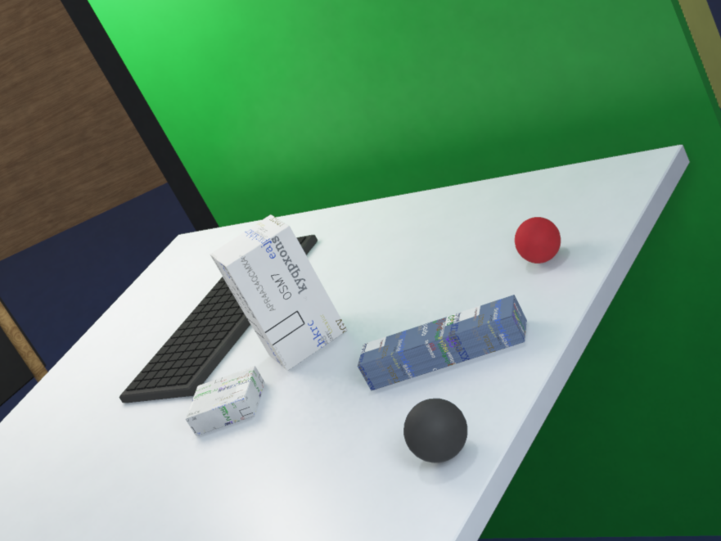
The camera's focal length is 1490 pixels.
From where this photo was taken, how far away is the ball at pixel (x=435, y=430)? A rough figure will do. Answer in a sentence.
The camera is 5 feet from the ball at pixel (x=435, y=430).
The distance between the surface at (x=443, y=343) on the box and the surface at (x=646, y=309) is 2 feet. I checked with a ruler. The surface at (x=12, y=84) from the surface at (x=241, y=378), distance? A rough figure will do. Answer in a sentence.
It comes to 11 feet.
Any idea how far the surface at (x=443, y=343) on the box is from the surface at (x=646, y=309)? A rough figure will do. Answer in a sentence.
You said it's 2 feet.
